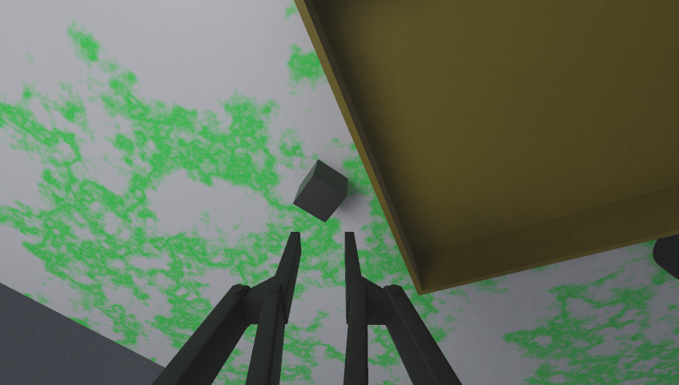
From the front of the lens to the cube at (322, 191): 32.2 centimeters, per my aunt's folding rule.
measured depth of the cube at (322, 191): 32.2 centimeters
